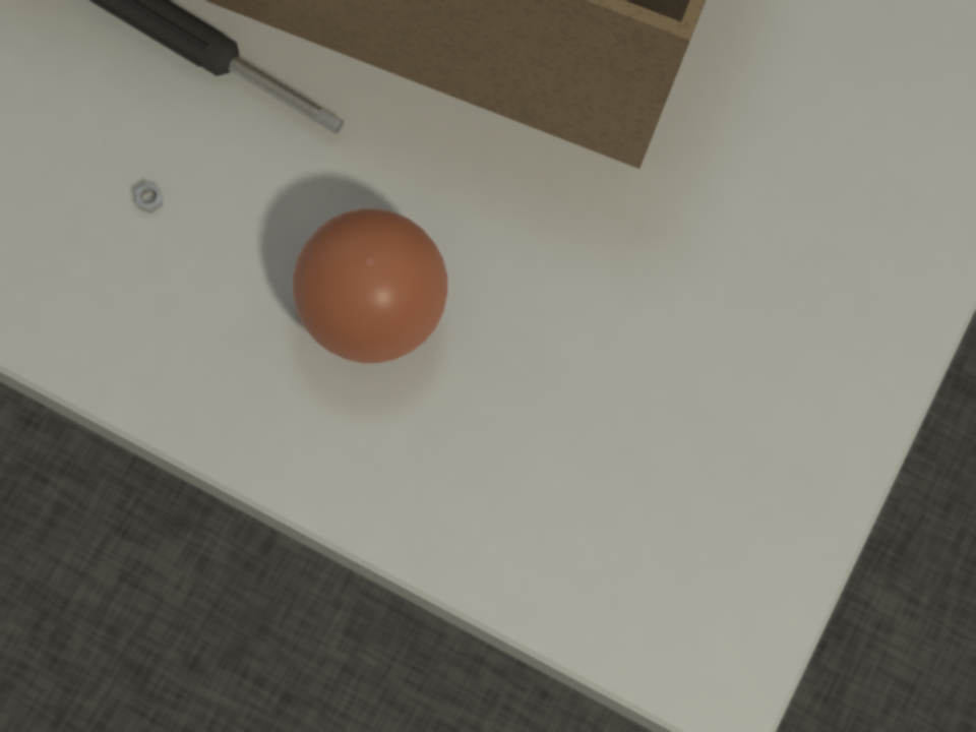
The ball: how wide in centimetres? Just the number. 5.5
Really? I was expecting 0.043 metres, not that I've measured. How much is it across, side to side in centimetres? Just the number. 5.5
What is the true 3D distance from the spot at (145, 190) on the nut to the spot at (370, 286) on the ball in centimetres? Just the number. 11.4
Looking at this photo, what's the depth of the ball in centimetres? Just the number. 65.2
